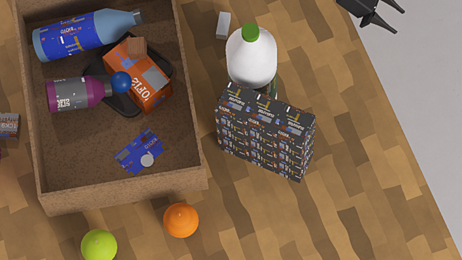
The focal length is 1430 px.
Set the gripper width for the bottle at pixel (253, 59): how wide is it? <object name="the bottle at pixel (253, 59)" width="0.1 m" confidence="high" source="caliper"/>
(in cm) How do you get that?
Real size = 10.0 cm (given)
Answer: 10.0 cm
